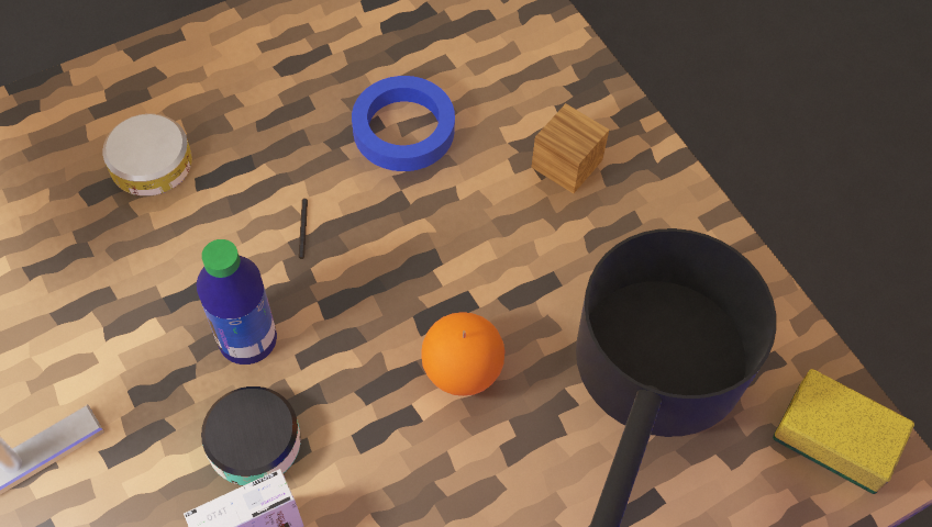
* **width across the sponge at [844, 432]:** 10.3 centimetres
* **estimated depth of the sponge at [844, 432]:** 100.2 centimetres
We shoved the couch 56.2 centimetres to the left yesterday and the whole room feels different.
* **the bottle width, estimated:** 5.4 centimetres
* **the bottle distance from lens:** 96.7 centimetres
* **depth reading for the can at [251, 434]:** 99.2 centimetres
